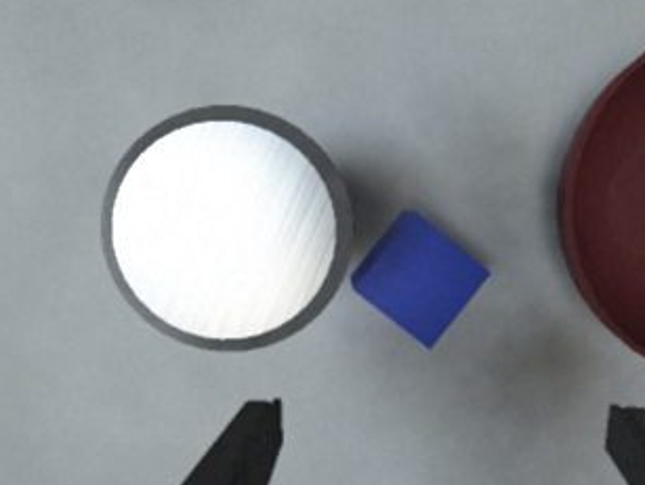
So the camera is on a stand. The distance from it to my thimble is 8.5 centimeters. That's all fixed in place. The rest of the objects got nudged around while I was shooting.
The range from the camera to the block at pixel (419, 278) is 21 centimeters.
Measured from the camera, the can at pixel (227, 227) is 12 centimeters away.
